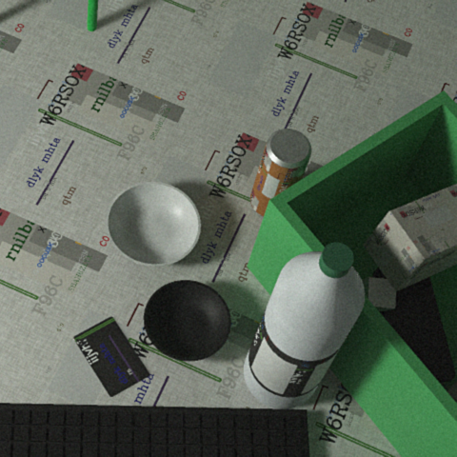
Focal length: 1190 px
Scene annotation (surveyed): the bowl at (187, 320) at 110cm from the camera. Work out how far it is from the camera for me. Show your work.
Distance from the camera = 110.0 cm (as stated)
There's nothing to calculate: the depth is 110.0 cm.
